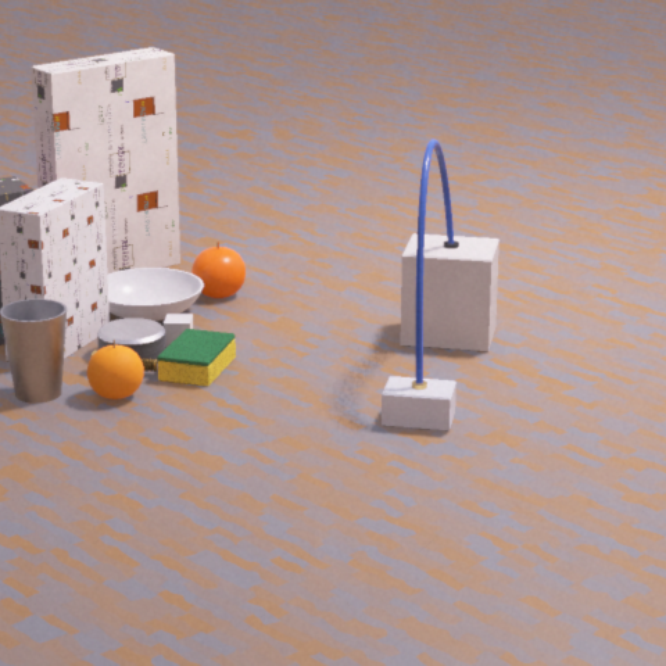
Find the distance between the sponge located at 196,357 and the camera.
Roughly 7.4 feet
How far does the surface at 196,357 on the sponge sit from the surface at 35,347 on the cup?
Roughly 0.7 feet
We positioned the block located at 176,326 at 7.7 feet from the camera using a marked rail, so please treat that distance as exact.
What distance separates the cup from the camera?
Roughly 7.1 feet
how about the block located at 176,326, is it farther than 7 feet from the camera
Yes
